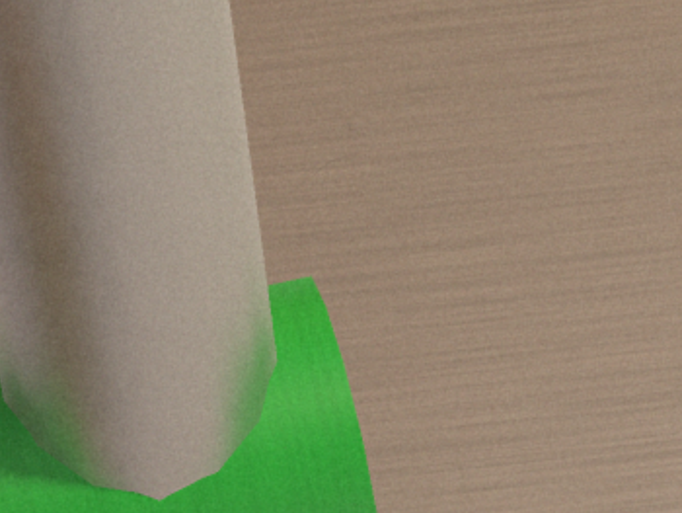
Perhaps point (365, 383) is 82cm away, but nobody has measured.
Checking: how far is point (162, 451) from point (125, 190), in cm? approx. 5.6cm
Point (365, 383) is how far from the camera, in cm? approx. 78.1cm
